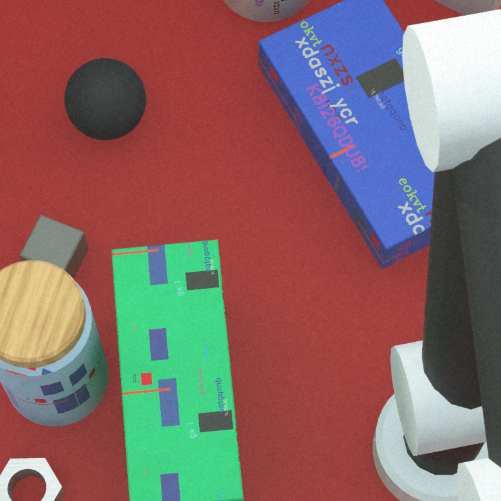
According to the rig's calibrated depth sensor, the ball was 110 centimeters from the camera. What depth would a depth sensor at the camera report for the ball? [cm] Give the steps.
Depth ≈ 110.0 cm (given)
Answer: 110.0 cm
